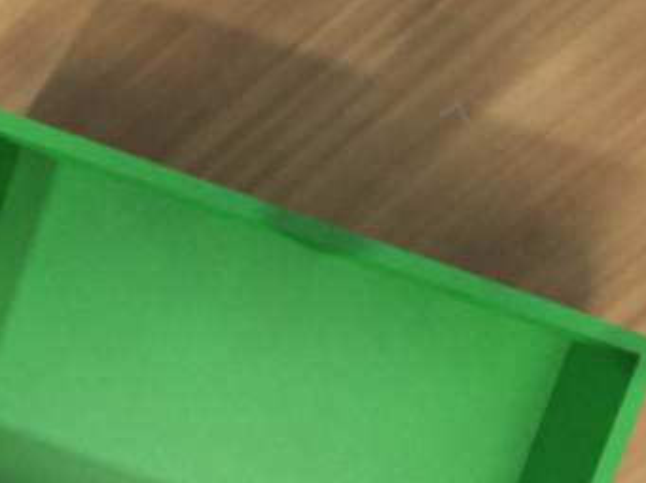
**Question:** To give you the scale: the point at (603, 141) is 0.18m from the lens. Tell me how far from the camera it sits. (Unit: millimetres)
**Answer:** 180 millimeters

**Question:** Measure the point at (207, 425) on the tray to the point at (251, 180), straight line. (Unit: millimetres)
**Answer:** about 52 millimeters

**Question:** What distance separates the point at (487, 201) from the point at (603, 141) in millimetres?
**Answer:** about 26 millimeters

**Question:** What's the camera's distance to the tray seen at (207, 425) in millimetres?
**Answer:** about 170 millimeters

